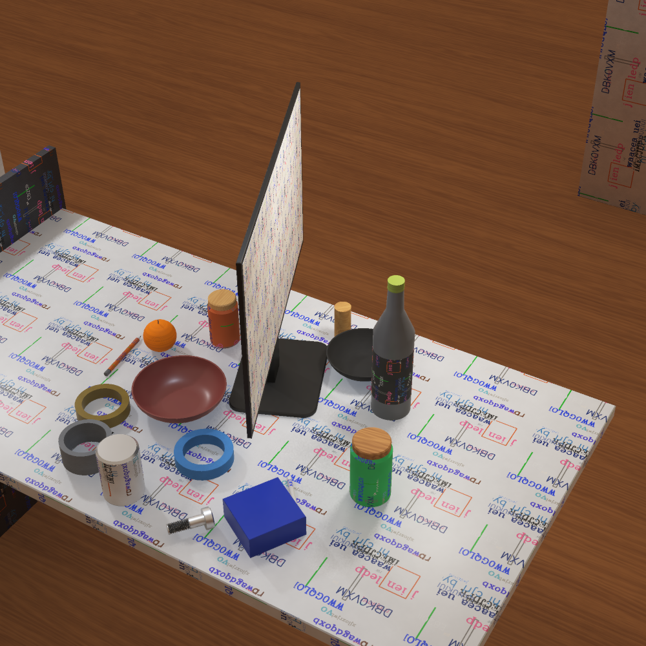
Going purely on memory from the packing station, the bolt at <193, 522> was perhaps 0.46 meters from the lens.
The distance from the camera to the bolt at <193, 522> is 1.92 meters.
